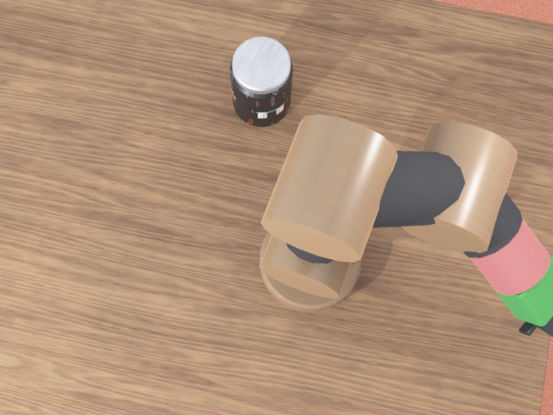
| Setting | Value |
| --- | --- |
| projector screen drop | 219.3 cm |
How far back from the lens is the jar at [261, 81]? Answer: 118 cm
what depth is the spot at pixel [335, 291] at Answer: 108.1 cm
